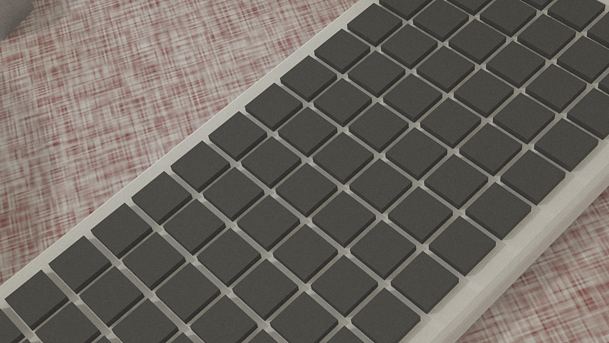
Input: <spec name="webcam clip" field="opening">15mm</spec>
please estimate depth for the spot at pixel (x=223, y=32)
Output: 423mm
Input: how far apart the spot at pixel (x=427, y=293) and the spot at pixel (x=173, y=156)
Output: 113mm
